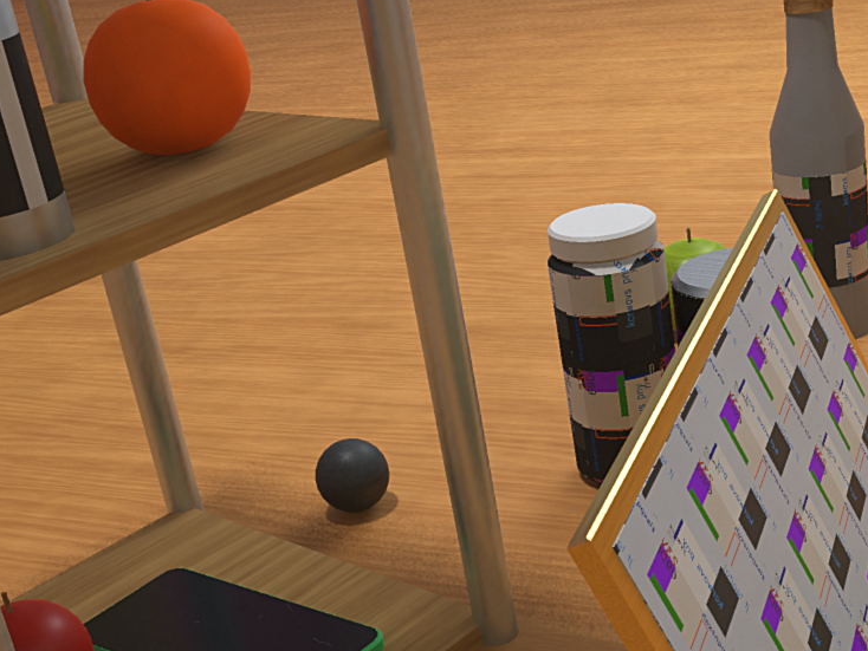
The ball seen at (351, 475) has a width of 4.1 centimeters.
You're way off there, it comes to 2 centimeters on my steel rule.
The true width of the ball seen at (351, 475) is 2 centimeters.
